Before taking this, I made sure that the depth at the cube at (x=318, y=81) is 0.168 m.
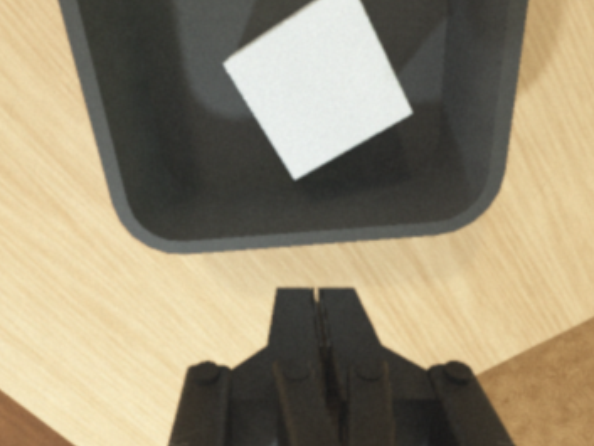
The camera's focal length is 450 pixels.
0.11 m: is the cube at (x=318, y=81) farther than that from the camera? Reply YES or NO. YES
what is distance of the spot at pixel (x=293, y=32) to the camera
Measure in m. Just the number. 0.161
